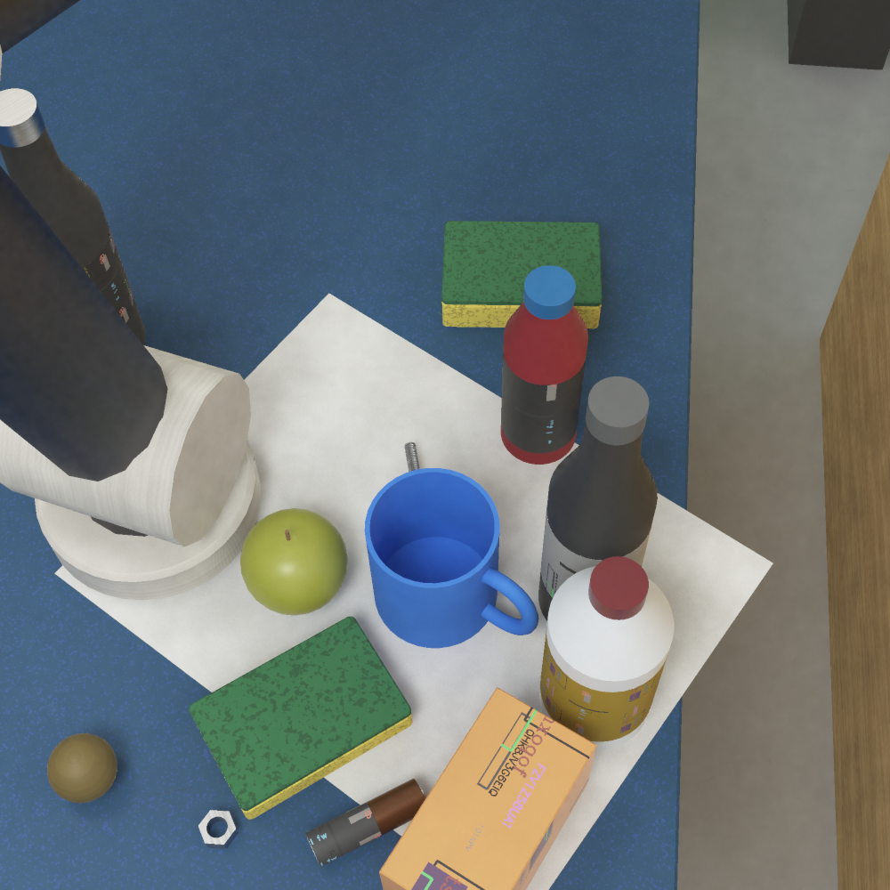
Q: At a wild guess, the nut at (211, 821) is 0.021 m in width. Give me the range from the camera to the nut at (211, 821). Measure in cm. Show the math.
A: Real size ≈ 1.9 cm
Opposite edges: (202, 836), (233, 823)
Size in pixels = √((233 - 202)² + (836 - 823)²) = 34 px
Focal length ≈ 1350 px
Depth = focal length · real size / size in pixels = 1350 · 1.9 / 34 = 75.4 cm
